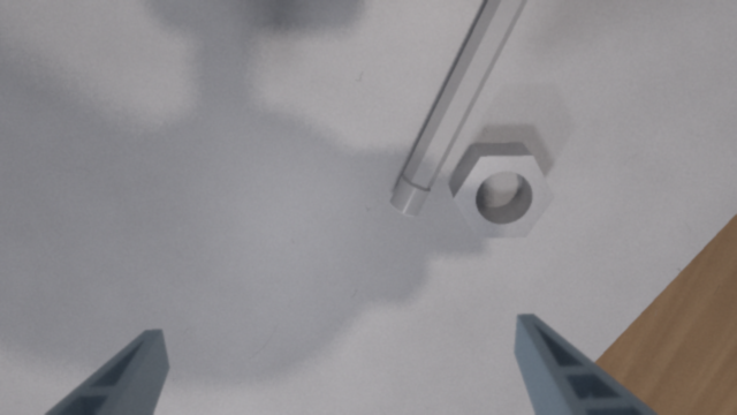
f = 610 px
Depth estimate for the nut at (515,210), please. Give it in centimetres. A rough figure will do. 19 centimeters
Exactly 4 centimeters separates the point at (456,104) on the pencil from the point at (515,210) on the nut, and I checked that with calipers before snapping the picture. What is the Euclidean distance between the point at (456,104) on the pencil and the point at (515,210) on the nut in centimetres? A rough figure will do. 4 centimeters
